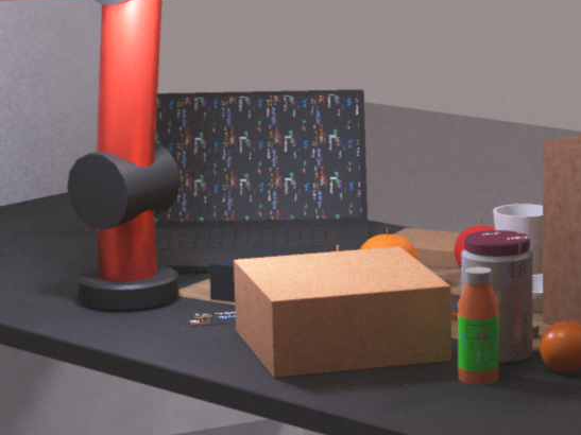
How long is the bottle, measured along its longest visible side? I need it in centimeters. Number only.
13
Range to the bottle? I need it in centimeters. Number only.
240
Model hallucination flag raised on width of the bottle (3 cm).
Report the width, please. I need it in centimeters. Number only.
4
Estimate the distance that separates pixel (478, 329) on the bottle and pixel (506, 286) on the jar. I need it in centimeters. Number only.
8
